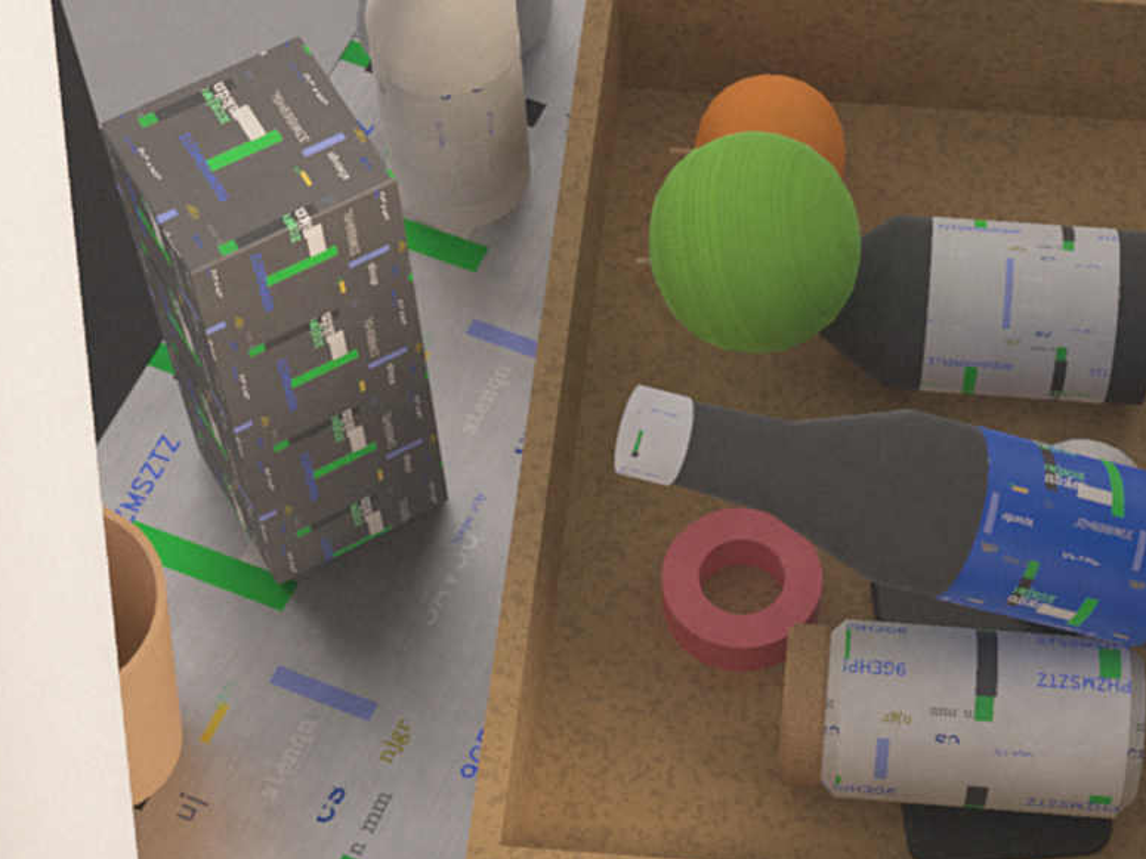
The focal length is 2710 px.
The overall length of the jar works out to 0.12m.
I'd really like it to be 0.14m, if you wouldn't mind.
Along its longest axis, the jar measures 0.12m.
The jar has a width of 0.06m.
